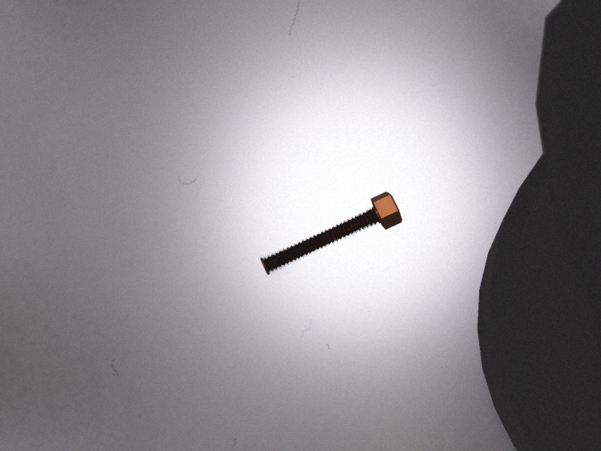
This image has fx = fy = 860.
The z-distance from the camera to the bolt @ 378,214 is 21.3 centimetres.
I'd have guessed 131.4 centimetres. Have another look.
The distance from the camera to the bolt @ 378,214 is 21.3 centimetres.
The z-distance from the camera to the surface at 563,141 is 11.3 centimetres.
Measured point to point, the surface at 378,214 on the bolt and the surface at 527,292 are 4.8 centimetres apart.
